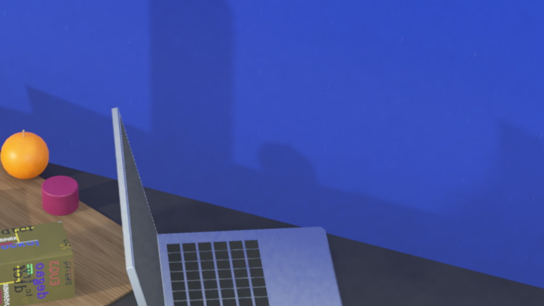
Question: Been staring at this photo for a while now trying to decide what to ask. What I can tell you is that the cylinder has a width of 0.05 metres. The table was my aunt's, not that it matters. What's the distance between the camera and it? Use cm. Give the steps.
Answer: Actual span = 5.0 cm, as given
Edges: (41, 196), (78, 194)
Span in pixels = √((78 - 41)² + (196 - 194)²) = 37 px
Focal length ≈ 2020 px
Depth = focal length × actual span / span in pixels = 2020 × 5.0 / 37 = 273.0 cm
